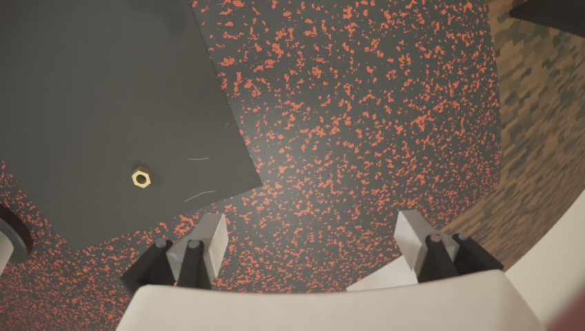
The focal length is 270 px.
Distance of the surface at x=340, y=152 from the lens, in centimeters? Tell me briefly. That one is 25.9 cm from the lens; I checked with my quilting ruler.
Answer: The range from the camera to the surface at x=340, y=152 is 25.9 cm.
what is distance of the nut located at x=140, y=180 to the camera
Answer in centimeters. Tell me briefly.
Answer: The camera is separated from the nut located at x=140, y=180 by 21.9 cm.
